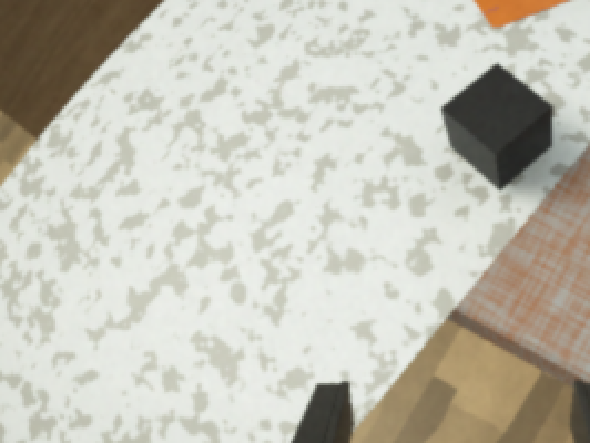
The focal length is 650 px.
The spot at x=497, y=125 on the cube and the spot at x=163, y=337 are 0.15 m apart.
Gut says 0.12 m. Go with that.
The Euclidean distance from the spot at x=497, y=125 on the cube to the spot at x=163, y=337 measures 0.15 m.
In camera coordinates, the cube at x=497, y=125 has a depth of 0.21 m.
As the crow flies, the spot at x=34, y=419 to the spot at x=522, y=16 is 0.28 m.
